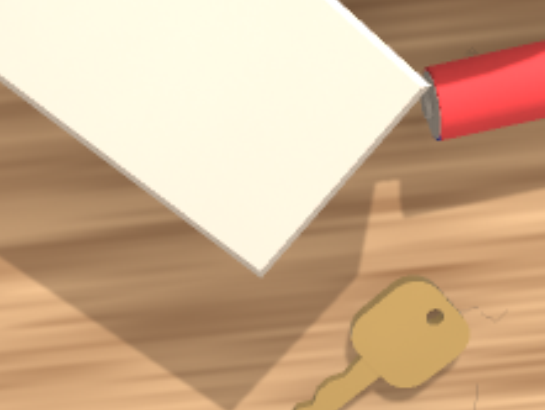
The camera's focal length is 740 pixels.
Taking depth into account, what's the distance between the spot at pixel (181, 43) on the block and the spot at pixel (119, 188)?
The distance is about 4.6 cm.
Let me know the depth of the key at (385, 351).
Approximately 16.5 cm.
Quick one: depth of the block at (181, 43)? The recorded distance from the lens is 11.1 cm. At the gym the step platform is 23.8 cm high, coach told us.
That's 11.1 cm.
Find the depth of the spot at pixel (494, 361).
It's 15.8 cm away.
